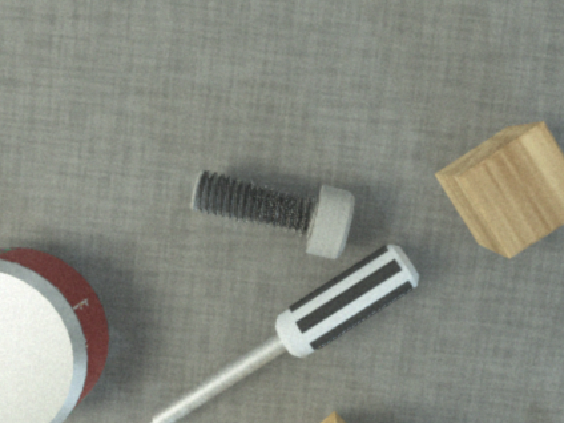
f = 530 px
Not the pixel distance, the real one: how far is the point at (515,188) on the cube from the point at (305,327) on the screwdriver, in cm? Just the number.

10.5

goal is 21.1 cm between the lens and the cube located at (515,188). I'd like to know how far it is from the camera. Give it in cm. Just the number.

20.6

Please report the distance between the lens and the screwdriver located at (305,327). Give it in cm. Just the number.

23

